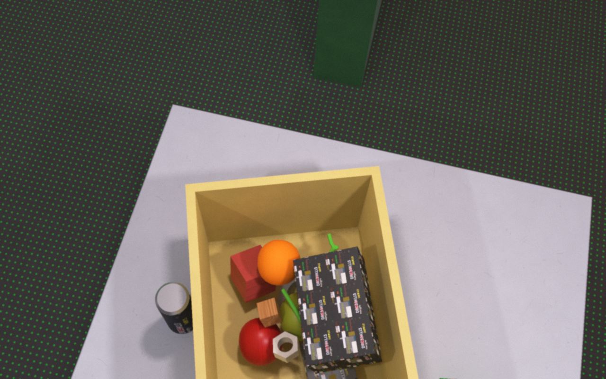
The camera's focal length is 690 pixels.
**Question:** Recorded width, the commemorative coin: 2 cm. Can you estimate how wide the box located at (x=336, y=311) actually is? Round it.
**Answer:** around 11 cm

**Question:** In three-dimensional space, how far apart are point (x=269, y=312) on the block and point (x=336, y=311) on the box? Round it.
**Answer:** around 13 cm

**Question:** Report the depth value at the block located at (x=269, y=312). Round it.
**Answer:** around 109 cm

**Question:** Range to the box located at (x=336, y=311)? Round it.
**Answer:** around 102 cm

